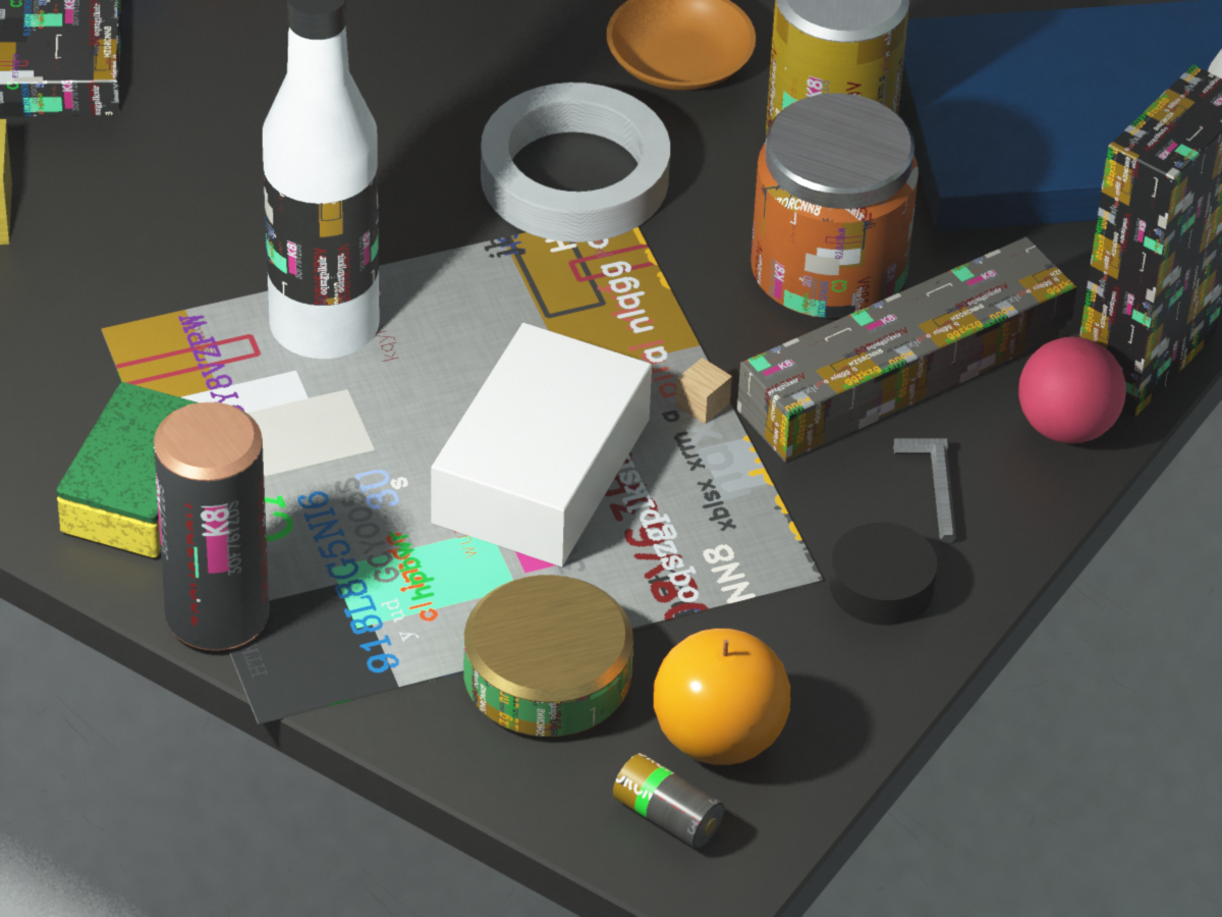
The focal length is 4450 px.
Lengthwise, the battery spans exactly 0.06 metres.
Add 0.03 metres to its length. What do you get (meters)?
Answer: 0.09 metres
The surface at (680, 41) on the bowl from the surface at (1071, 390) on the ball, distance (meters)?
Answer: 0.42 metres
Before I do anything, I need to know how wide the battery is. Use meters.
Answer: 0.03 metres
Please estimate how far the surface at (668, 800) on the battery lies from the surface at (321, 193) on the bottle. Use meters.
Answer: 0.42 metres
